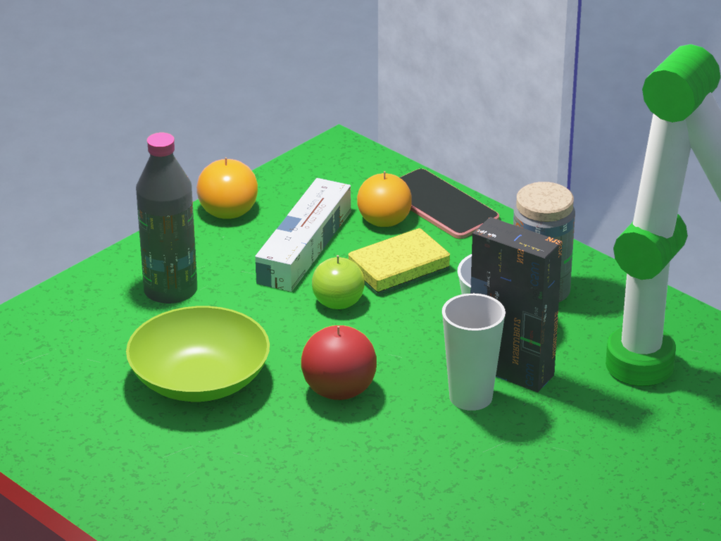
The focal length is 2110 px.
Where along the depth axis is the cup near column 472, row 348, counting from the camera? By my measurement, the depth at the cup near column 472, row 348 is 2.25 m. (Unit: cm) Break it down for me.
Depth = 225.0 cm (your figure)
So the depth is 225.0 cm.
